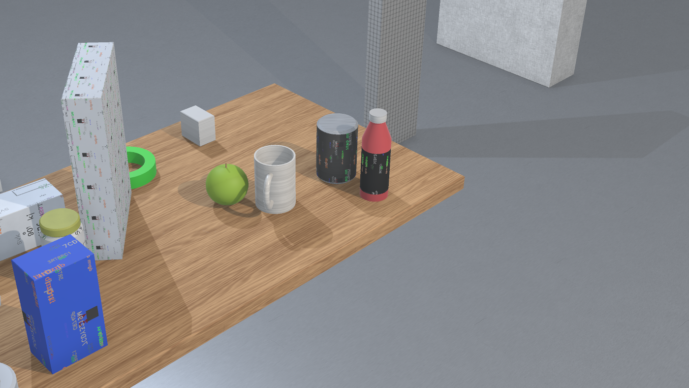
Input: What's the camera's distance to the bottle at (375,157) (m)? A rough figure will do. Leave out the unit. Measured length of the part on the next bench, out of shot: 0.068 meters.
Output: 1.6
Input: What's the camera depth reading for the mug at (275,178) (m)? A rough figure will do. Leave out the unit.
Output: 1.5
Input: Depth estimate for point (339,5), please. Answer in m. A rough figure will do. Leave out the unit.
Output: 4
